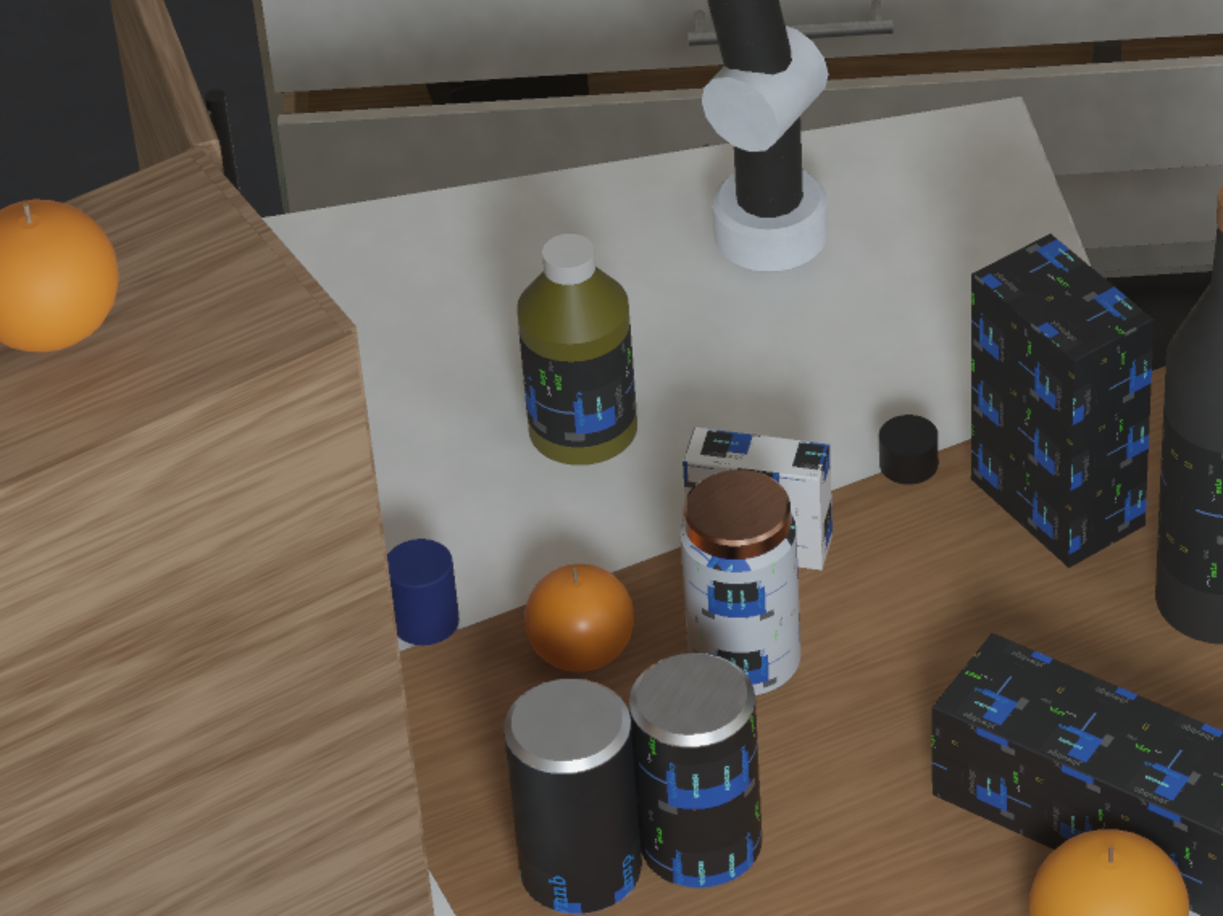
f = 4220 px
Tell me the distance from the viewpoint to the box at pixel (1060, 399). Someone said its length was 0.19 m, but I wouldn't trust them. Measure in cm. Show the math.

Actual size ~ 18.7 cm
Edge pixels: (1062, 244), (1062, 562)
Apparent size = 562 - 244 = 318 px
Distance = focal length * actual size / apparent size = 4220 * 18.7 / 318 = 248.2 cm
